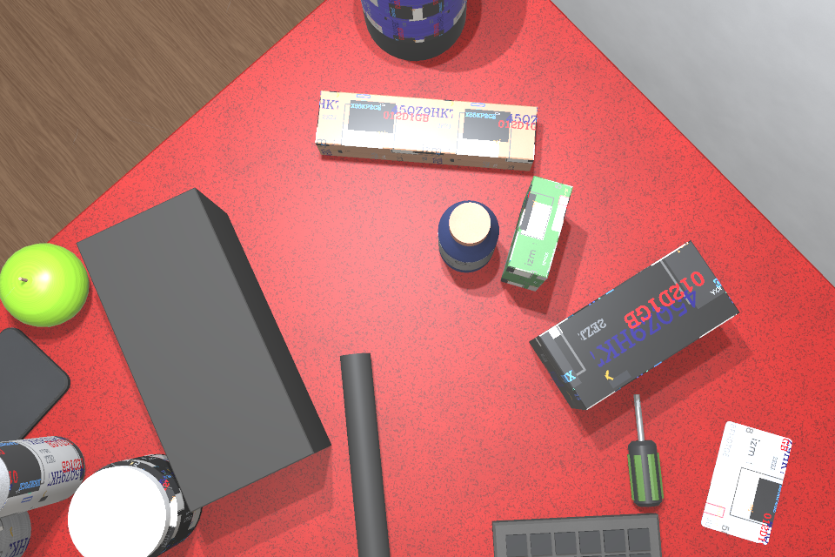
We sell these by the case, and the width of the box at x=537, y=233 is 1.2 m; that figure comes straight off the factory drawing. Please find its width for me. That 1.2 m doesn't fit this picture. I'd estimate 1.2 inches.
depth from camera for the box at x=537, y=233 25.4 inches
